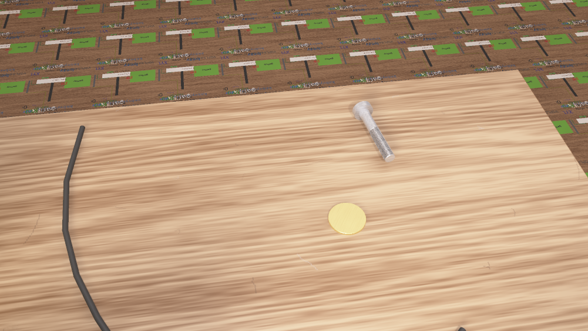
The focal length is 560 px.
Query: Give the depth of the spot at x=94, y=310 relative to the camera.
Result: 32.3 centimetres
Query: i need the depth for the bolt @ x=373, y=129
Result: 41.3 centimetres
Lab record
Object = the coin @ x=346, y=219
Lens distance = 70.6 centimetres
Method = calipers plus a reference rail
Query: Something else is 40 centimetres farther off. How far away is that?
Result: 110.6 centimetres
